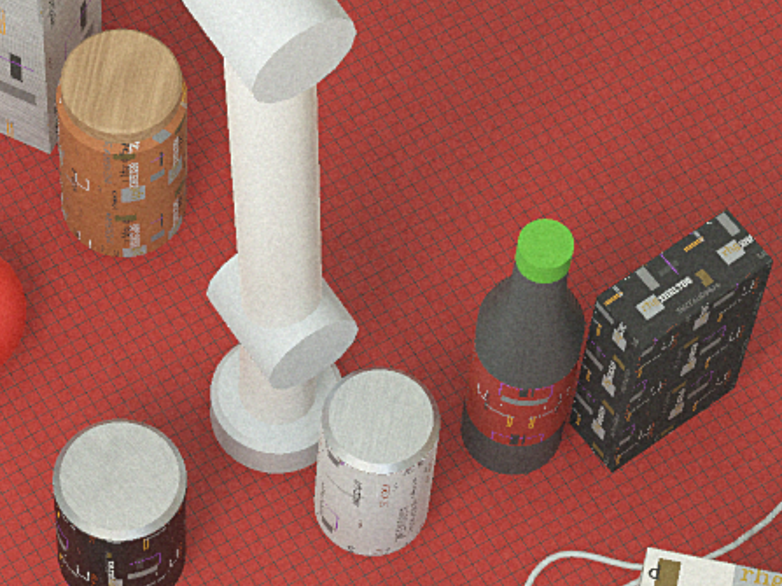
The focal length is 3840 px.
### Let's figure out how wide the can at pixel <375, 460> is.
The can at pixel <375, 460> measures 0.06 m across.

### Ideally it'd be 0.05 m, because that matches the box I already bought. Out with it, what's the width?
Measured across, the can at pixel <375, 460> comes to 0.06 m.

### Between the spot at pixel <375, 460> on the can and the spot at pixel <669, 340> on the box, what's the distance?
Between the spot at pixel <375, 460> on the can and the spot at pixel <669, 340> on the box, the distance is 0.18 m.

